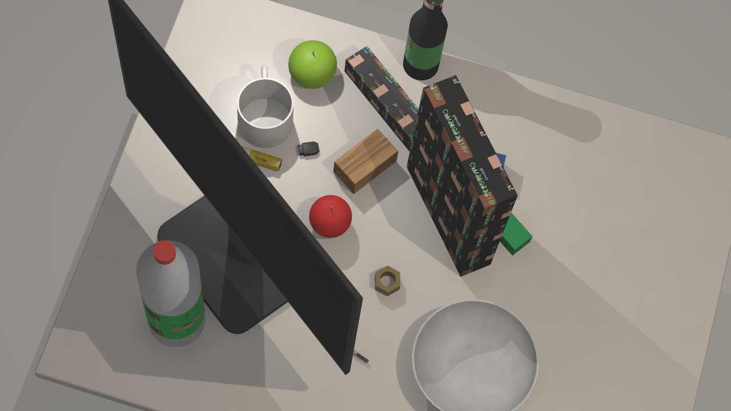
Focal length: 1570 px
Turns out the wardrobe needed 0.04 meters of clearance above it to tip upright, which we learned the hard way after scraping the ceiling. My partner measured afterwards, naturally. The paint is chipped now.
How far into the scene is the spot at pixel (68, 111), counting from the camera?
3.29 meters

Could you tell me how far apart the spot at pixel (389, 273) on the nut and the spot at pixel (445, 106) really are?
0.33 meters

